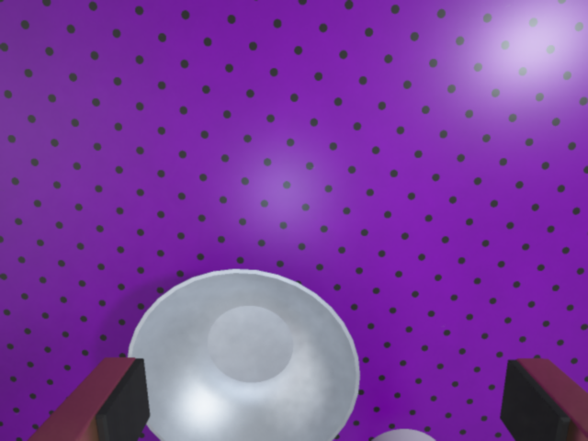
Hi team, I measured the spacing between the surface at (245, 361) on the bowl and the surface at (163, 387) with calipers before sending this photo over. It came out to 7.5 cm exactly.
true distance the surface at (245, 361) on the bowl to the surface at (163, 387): 7.5 cm
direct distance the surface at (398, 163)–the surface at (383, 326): 15 cm
